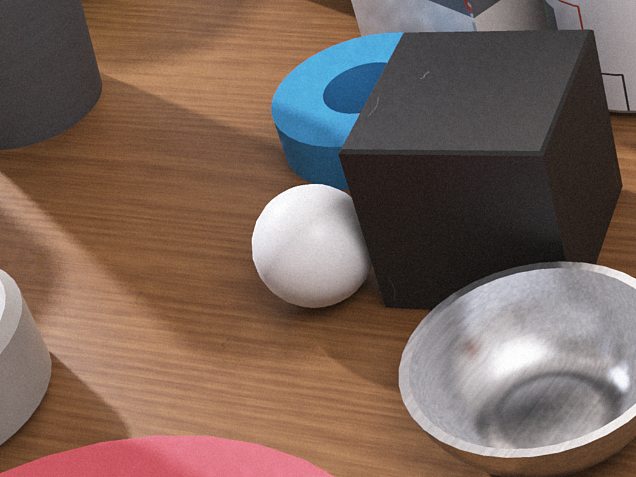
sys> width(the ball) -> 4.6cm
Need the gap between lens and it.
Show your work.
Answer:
Physical size = 4.6 cm, as given
Opposite edges: (255, 264), (361, 231)
Size in pixels = sqrt((361 - 255)^2 + (264 - 231)^2) = 111 px
Focal length ≈ 1750 px
Distance = focal length * physical size / size in pixels = 1750 * 4.6 / 111 = 72.5 cm
